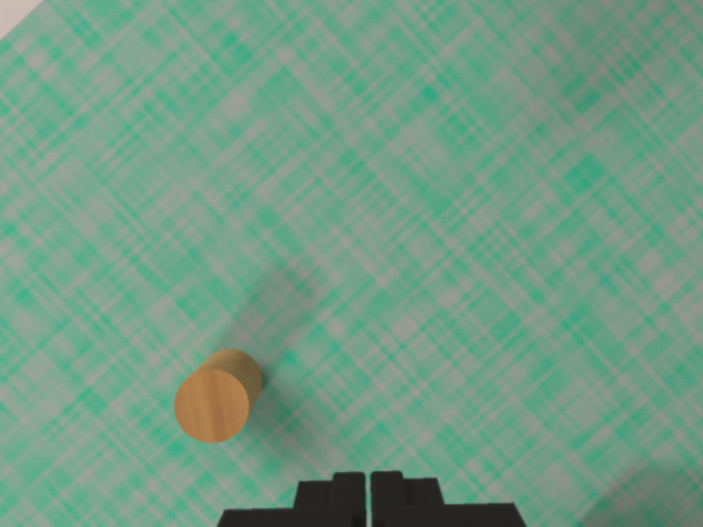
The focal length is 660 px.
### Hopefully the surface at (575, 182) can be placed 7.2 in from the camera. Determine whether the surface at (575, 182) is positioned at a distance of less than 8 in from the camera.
nope

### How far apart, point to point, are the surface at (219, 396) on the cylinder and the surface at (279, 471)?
approx. 2.1 in

